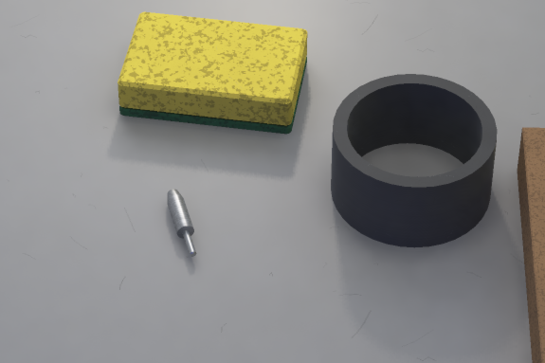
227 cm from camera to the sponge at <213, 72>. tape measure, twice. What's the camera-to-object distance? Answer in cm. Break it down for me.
Depth = 227.0 cm (from the question)
So the depth is 227.0 cm.
